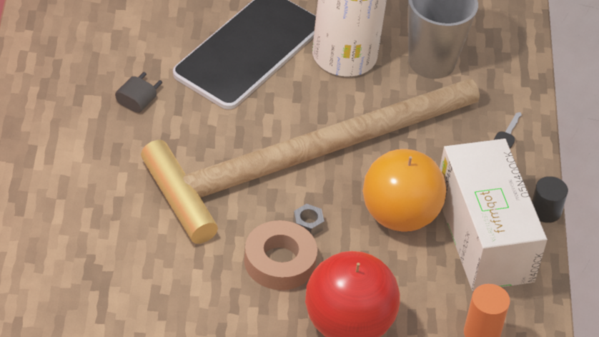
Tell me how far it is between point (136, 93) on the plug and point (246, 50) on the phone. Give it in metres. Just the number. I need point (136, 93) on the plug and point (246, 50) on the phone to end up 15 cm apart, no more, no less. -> 0.13
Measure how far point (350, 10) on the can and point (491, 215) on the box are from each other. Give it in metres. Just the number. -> 0.26
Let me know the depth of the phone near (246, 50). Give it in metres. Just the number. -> 1.71
